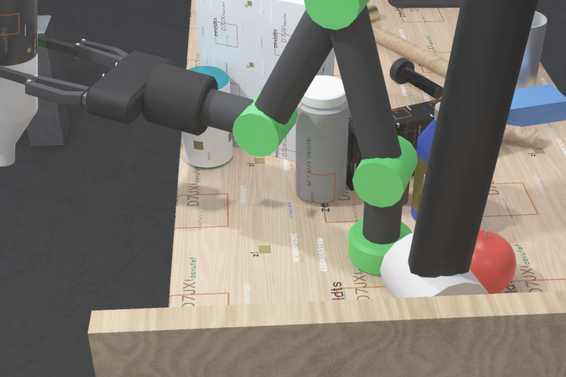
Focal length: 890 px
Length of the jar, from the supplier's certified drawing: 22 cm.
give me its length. 22 cm
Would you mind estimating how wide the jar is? 8.5 cm
